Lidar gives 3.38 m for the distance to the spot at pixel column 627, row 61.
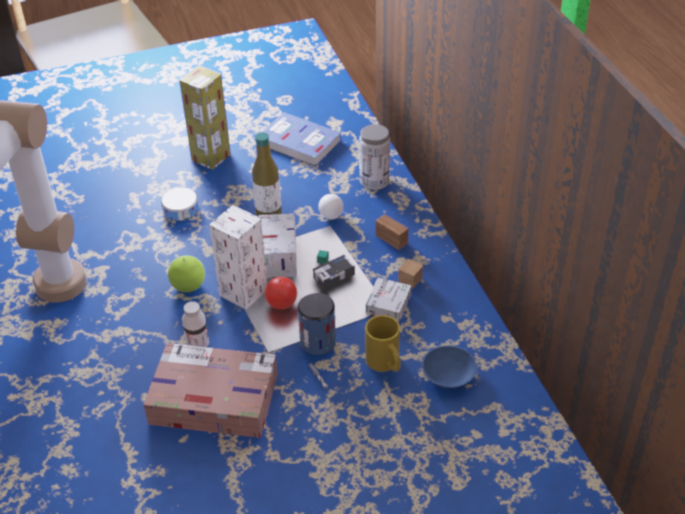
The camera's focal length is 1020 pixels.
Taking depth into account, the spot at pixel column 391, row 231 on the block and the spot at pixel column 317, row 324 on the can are 0.29 m apart.
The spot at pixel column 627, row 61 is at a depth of 3.38 m.
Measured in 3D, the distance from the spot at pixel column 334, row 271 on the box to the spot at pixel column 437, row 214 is 0.69 m.
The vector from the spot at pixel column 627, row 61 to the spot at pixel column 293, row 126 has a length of 1.72 m.
